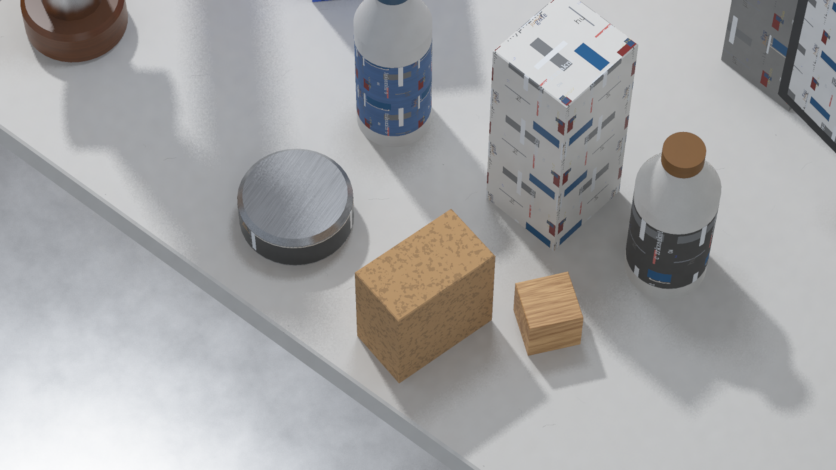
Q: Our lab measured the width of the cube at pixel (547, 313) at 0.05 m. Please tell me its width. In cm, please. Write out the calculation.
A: True size ≈ 5.0 cm (as stated)
There's nothing to calculate: the width is 5.0 cm.
